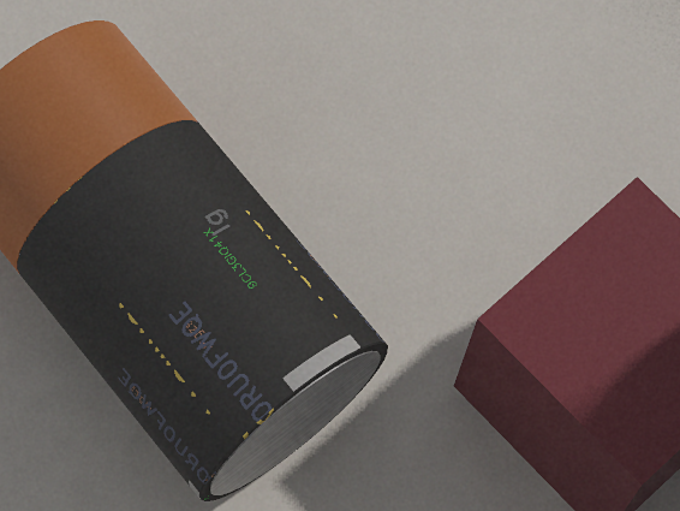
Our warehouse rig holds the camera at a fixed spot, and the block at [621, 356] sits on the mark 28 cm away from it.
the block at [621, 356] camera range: 28 cm
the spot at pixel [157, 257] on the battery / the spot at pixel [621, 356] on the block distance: 5.5 cm
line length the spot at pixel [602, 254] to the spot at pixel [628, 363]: 1.4 cm
